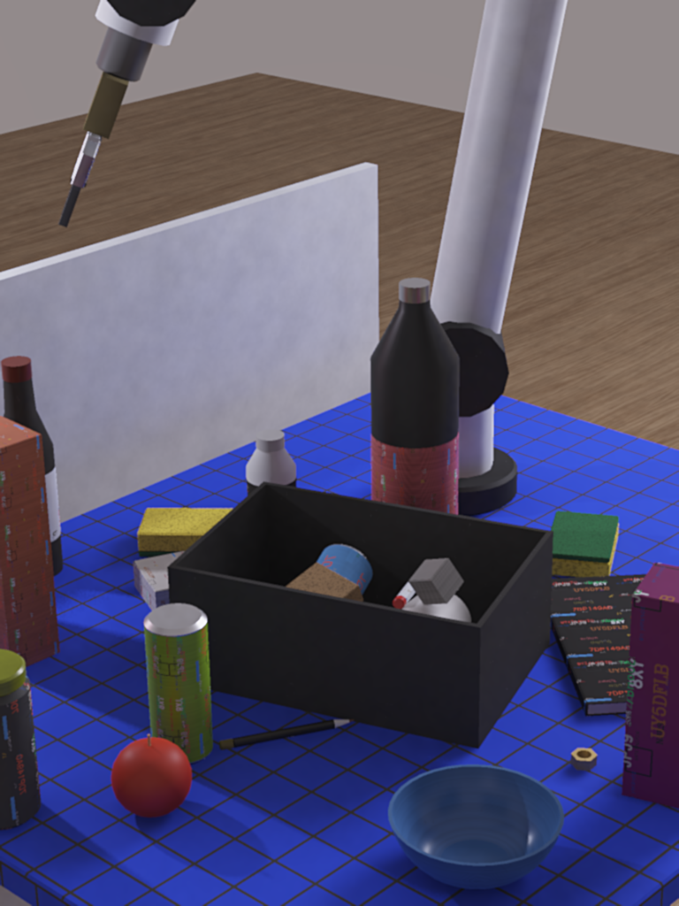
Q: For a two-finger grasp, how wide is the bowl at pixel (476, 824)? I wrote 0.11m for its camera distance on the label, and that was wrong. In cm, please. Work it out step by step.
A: Distance from the camera ~ 147.7 cm
Opposite edges: (391, 826), (561, 826)
Size in pixels = 561 - 391 = 170 px
Focal length ~ 1900 px
Physical size = distance from the camera * size in pixels / focal length = 147.7 * 170 / 1900 = 13.2 cm
